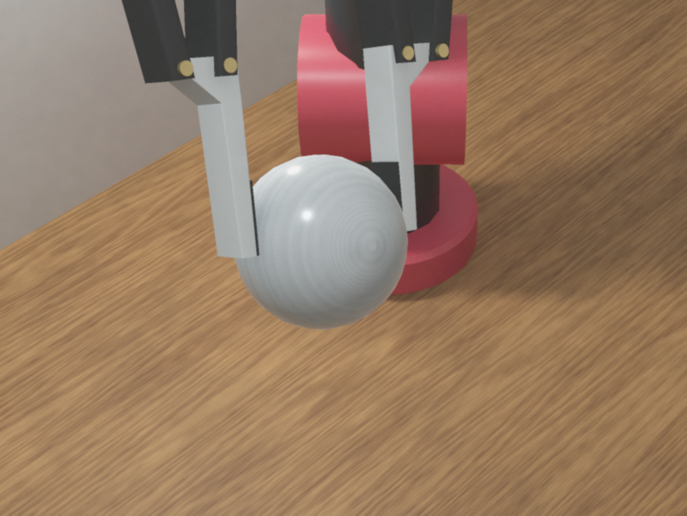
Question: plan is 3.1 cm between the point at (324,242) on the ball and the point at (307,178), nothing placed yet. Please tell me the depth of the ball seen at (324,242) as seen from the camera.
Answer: 40.5 cm

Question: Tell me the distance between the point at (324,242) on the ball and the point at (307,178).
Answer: 2.2 cm

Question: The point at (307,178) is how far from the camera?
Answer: 41.3 cm

